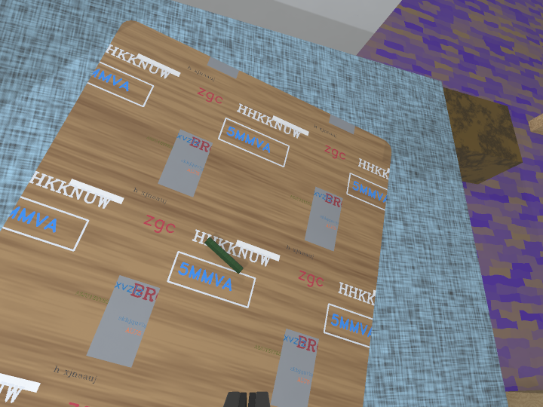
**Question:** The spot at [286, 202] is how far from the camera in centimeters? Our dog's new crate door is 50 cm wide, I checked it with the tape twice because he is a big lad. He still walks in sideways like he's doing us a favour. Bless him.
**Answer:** It's 41.6 cm away.

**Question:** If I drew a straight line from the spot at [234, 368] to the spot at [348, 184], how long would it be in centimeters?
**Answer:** Straight line: 22.8 cm.

